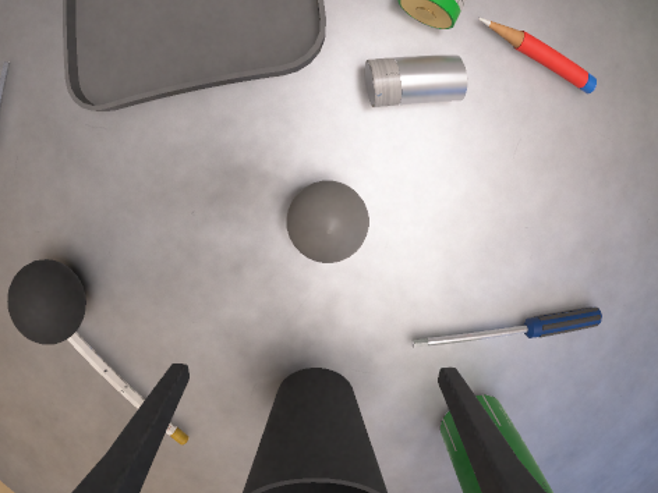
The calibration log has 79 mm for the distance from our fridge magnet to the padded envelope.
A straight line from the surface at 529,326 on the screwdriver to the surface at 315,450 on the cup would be 166 mm long.
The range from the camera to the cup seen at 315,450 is 157 mm.
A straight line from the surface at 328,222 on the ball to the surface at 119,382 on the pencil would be 203 mm long.
